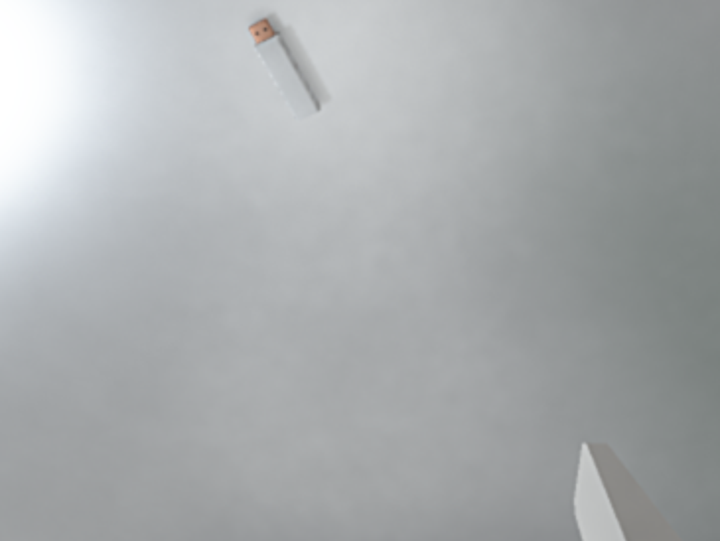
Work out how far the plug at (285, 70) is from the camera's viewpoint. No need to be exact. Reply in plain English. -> I'd say 0.32 m.
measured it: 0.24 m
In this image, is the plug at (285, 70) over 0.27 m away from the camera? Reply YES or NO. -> NO
